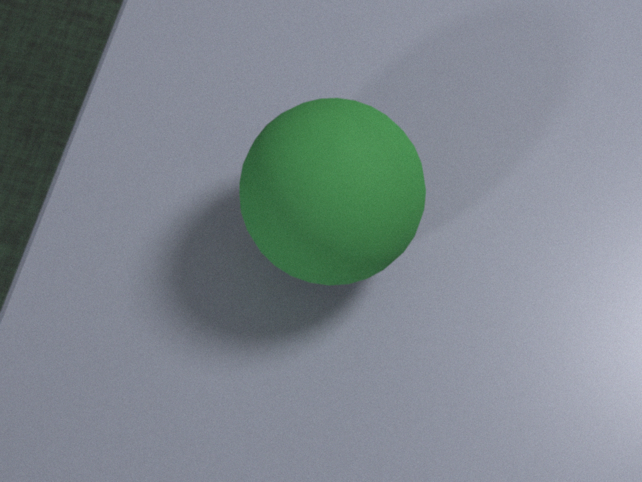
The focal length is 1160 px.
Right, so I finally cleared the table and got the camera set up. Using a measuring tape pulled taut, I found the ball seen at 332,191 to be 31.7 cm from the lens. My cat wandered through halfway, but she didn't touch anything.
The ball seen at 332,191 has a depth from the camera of 31.7 cm.
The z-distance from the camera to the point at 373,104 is 39.1 cm.
